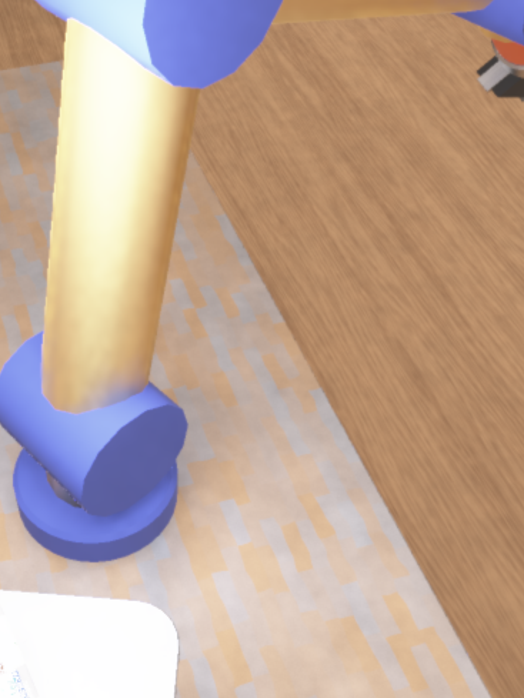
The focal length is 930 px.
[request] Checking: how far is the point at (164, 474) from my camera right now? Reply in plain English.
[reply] It's 675 mm away.
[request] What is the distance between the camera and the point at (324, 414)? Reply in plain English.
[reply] 801 mm or so.
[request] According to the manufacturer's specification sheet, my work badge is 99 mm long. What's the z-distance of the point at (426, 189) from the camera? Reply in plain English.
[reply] The depth is 2476 mm.
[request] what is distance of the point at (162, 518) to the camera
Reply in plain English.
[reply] About 691 mm.
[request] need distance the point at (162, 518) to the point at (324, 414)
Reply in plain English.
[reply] Approximately 184 mm.
